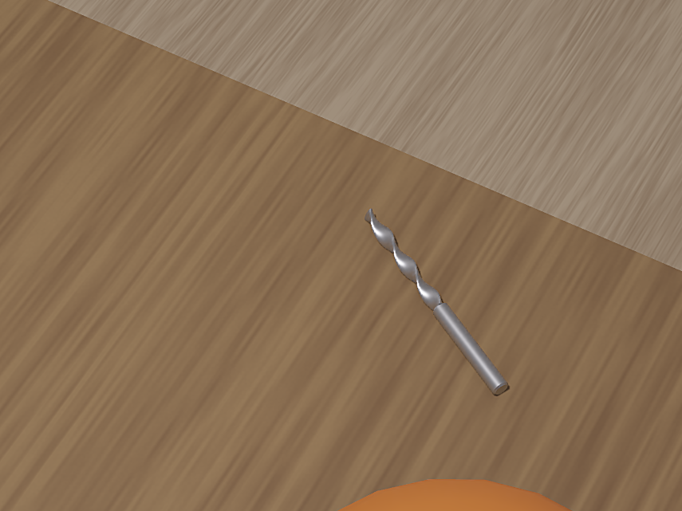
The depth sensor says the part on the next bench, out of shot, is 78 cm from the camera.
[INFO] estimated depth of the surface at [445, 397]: 35.5 cm
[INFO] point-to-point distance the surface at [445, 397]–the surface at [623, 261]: 5.2 cm
